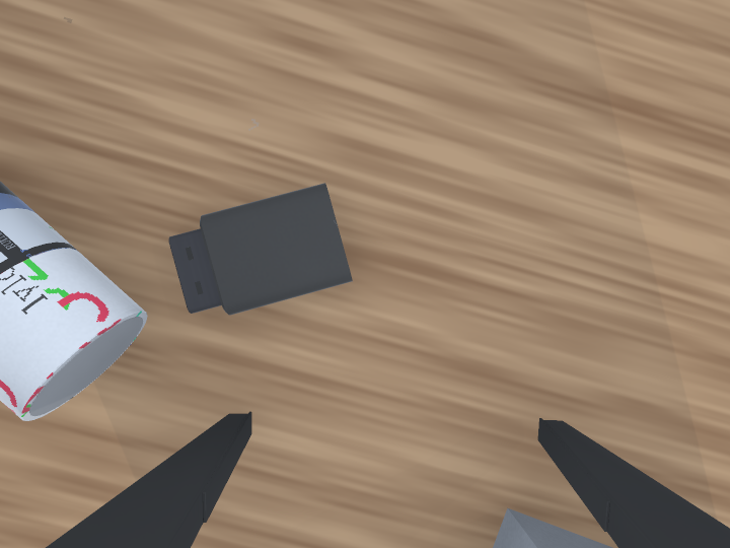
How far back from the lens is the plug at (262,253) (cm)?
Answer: About 11.9cm
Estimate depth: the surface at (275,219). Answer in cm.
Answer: About 11.9cm
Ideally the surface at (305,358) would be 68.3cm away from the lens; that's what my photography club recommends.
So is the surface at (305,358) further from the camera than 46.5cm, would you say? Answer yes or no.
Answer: No
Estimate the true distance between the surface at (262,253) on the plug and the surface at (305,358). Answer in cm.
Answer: About 3.2cm
